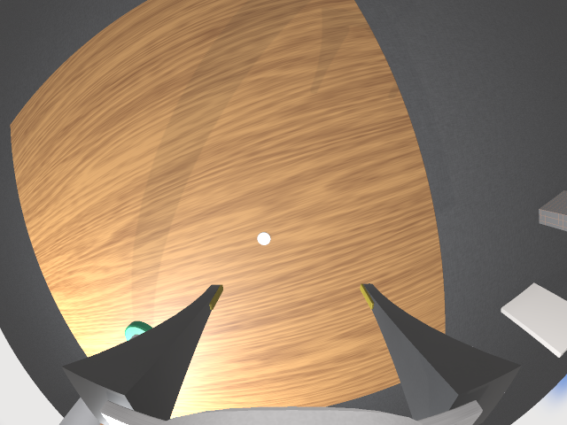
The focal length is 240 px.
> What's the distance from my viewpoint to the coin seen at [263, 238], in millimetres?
371
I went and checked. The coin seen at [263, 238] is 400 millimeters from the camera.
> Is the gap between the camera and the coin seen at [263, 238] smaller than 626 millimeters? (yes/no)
Yes
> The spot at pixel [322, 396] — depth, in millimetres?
463
